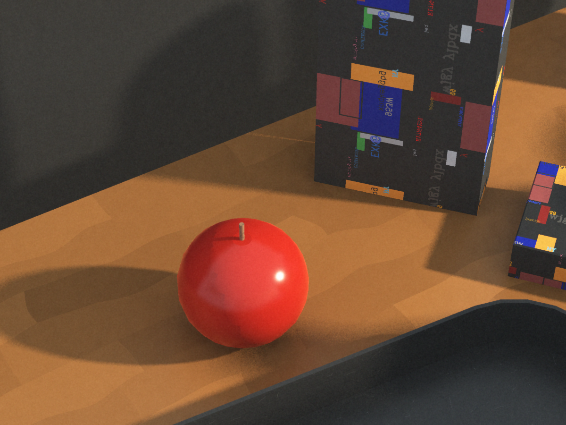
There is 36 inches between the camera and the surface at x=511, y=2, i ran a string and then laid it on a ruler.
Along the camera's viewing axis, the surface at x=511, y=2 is 36 inches out.
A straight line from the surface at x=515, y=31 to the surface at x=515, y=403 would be 16.7 inches long.
